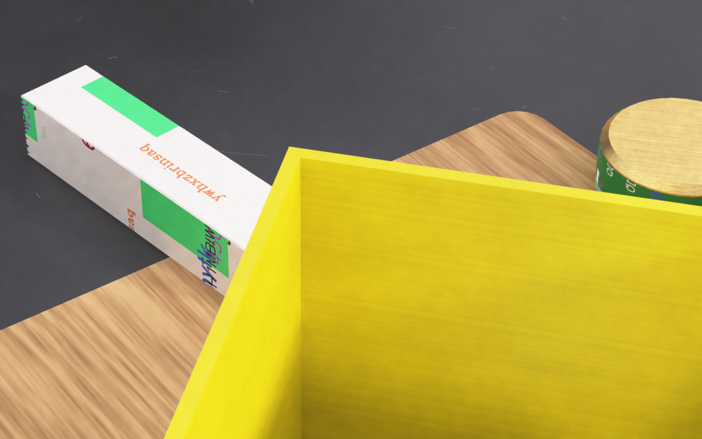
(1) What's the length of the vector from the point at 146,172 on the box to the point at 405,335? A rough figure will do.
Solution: Somewhere around 0.22 m.
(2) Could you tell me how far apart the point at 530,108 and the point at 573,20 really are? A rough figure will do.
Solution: Somewhere around 0.1 m.
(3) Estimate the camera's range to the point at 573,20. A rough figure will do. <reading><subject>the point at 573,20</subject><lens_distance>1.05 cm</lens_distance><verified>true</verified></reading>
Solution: About 1.05 m, going by the photo. Is 1.05 cm a typo?
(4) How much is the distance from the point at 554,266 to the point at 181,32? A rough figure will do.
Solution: Close to 0.44 m.
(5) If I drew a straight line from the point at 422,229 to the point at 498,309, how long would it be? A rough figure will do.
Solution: approx 0.05 m
